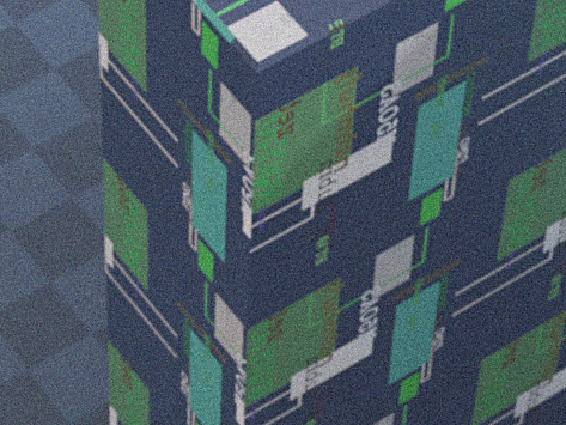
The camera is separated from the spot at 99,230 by 0.607 meters.
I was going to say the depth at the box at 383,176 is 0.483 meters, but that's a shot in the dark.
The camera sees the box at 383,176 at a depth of 0.443 meters.
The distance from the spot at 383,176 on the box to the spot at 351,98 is 0.025 meters.
